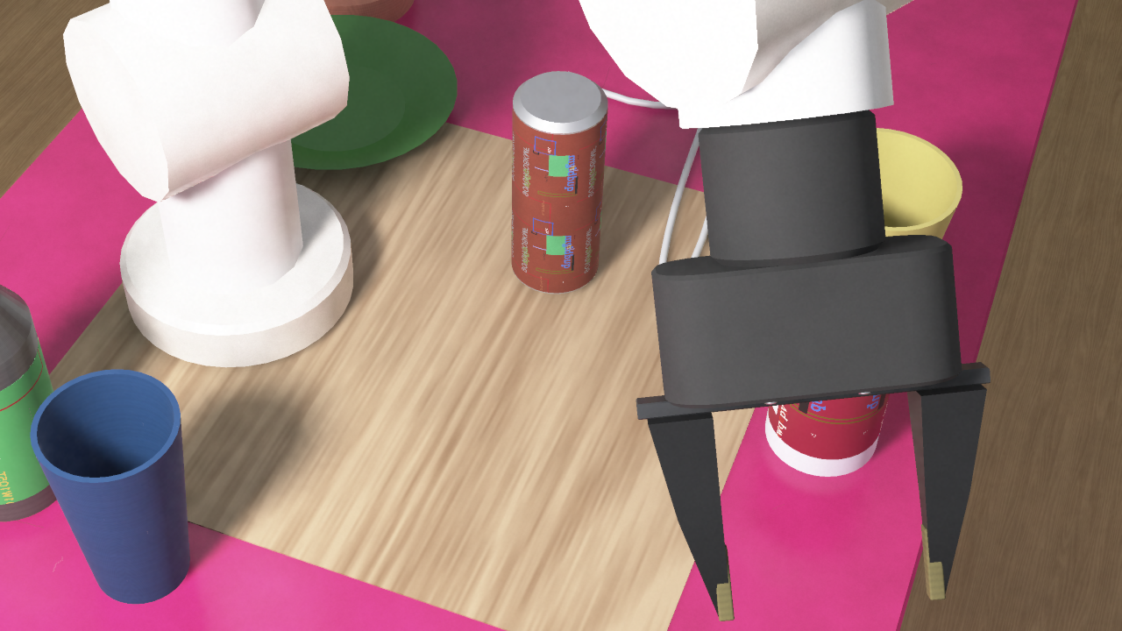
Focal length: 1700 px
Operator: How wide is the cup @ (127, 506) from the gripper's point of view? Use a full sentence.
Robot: The true width of the cup @ (127, 506) is 6.2 centimeters.
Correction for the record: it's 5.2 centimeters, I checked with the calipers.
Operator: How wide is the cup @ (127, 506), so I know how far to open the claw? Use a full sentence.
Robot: The cup @ (127, 506) measures 5.2 centimeters across.
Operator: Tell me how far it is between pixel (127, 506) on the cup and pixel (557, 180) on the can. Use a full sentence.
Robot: A straight line from pixel (127, 506) on the cup to pixel (557, 180) on the can would be 25.3 centimeters long.
